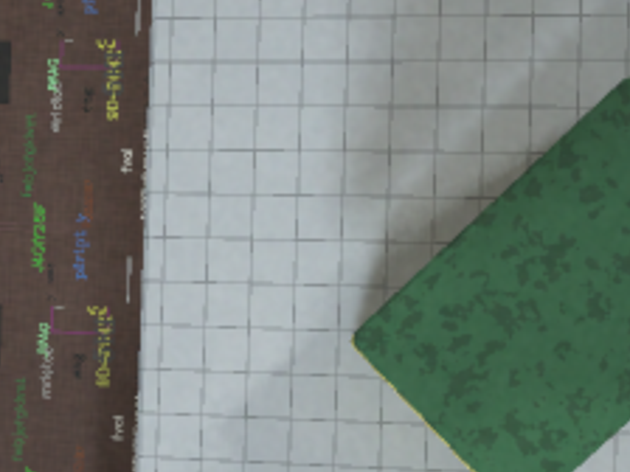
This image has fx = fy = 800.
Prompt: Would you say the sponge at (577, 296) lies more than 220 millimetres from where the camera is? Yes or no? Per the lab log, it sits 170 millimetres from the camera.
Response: No

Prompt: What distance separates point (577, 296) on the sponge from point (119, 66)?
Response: 927 millimetres

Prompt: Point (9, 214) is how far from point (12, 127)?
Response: 111 millimetres

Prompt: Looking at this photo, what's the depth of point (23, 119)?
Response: 1013 millimetres

